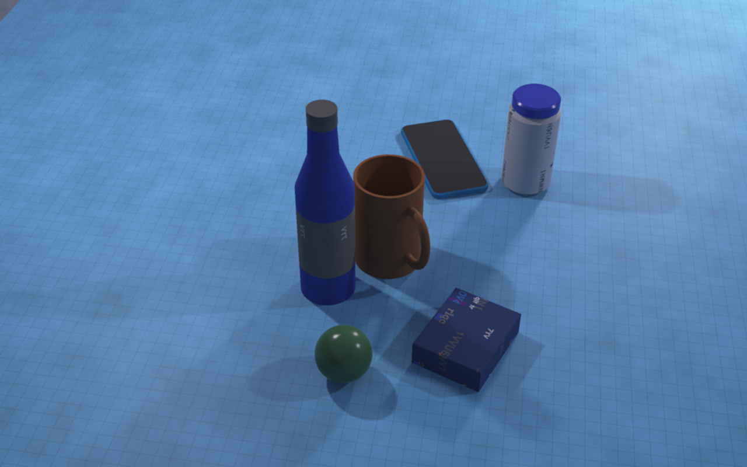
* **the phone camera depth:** 124 cm
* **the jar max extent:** 13.3 cm
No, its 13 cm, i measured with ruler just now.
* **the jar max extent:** 13 cm
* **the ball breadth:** 5.4 cm
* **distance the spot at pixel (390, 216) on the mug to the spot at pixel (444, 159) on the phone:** 23.1 cm
